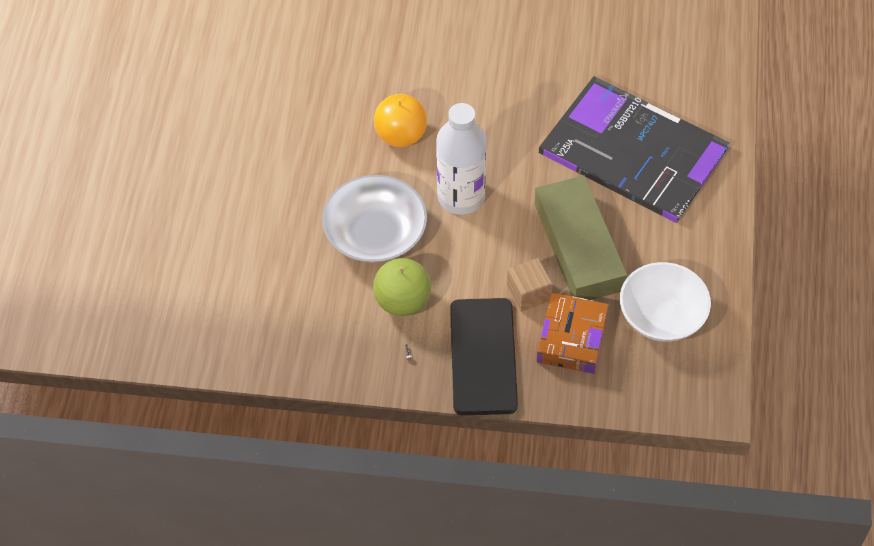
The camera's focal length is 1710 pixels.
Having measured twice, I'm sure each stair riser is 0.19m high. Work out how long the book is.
0.19m
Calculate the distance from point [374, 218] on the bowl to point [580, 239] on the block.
0.25m
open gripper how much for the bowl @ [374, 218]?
0.12m
